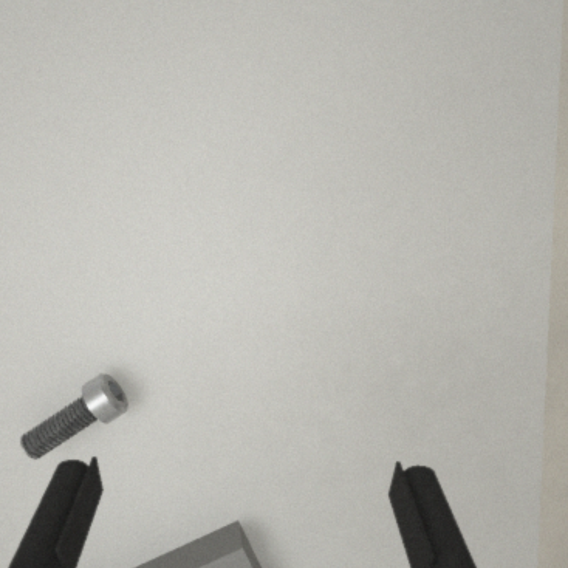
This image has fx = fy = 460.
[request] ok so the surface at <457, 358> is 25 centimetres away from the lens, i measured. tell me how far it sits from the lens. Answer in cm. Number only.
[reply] 25
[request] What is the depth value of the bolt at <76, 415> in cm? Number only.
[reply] 20
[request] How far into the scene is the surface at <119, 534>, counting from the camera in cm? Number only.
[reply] 23
